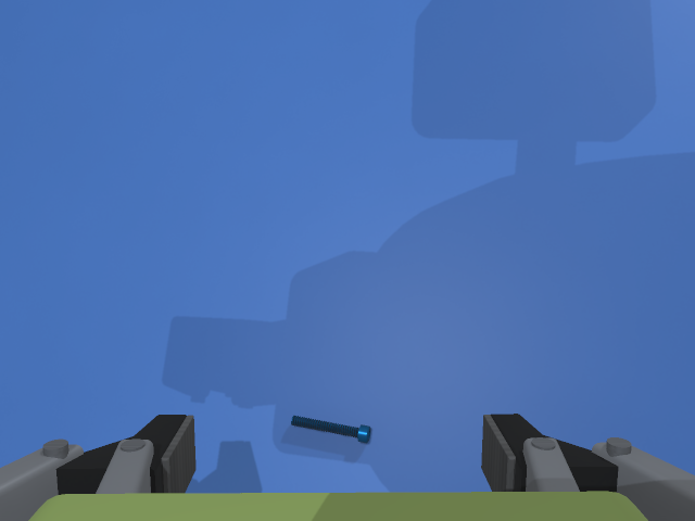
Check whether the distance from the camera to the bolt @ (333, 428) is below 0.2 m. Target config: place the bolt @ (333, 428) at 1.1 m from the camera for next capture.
Yes
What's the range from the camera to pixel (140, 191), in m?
0.21
